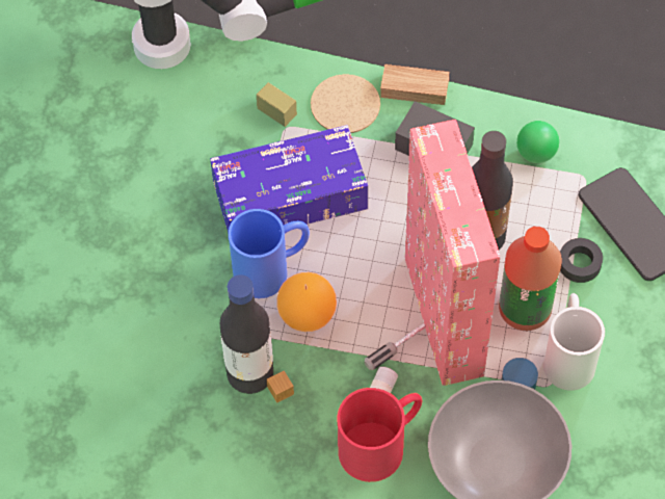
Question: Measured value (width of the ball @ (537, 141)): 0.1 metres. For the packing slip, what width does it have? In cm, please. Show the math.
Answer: True span = 10.0 cm (from the question)
There's nothing to calculate: the width is 10.0 cm.
